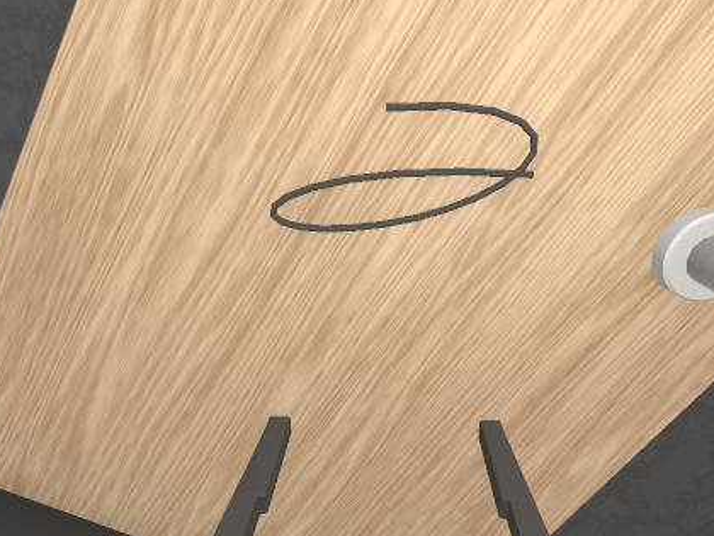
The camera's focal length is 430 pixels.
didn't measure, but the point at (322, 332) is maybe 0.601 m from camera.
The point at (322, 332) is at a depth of 0.432 m.
